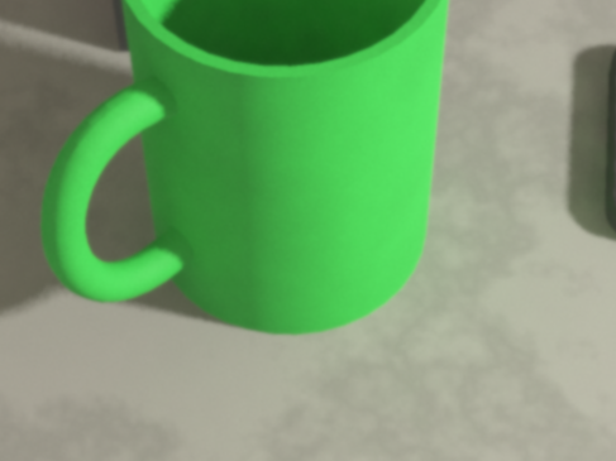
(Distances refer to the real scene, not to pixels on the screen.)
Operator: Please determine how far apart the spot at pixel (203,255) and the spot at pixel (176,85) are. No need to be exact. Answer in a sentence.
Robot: They're about 6 cm apart.
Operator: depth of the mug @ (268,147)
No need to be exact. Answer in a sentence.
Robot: It's about 34 cm away.
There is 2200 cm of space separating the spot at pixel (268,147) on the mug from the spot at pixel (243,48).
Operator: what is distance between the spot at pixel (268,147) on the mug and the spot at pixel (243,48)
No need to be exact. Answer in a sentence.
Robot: 2200 cm can't be right. It looks like about 8 cm.
